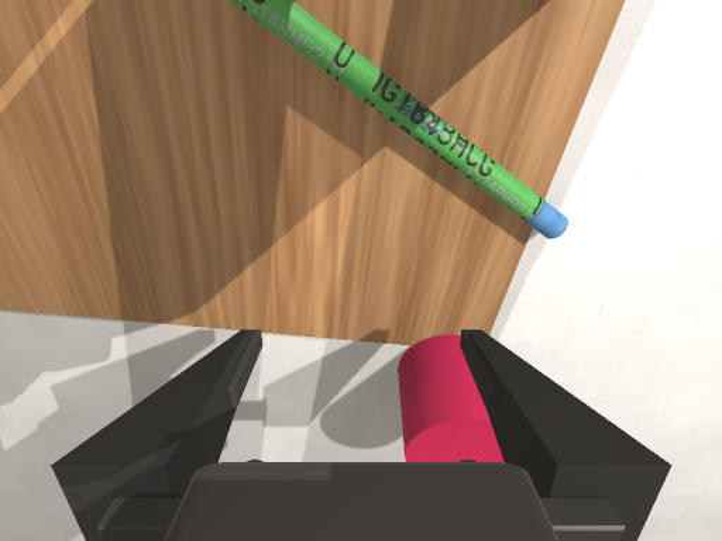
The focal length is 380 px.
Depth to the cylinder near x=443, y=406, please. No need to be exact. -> I'd estimate 0.14 meters.
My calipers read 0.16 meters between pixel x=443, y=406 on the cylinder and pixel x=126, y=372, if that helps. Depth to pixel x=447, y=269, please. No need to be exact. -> Depth: 0.15 meters.
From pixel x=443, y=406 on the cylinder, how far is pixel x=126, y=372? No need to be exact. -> It comes to 0.16 meters.
